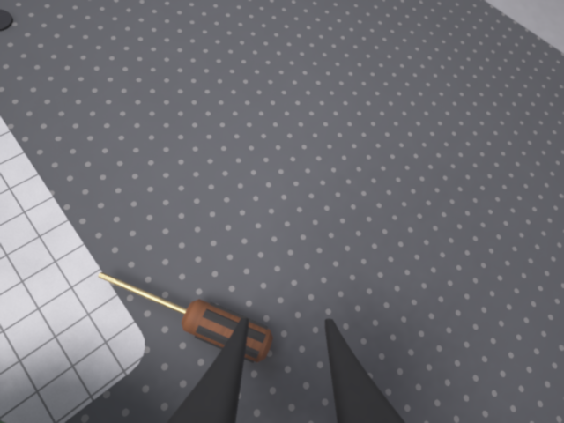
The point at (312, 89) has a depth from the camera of 10.7 inches.
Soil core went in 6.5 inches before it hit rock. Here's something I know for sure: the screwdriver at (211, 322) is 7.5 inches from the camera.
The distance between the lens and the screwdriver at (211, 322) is 7.5 inches.
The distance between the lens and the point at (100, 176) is 9.1 inches.
